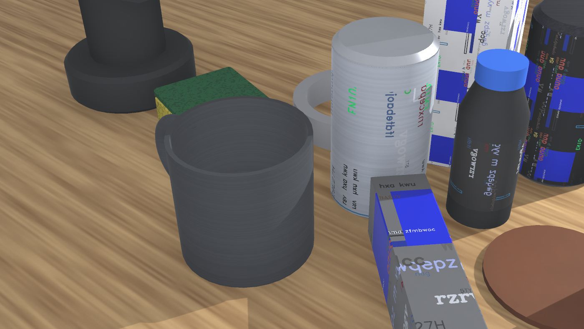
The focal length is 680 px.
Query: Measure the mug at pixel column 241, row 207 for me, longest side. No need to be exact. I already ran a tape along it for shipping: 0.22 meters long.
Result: 0.22 meters
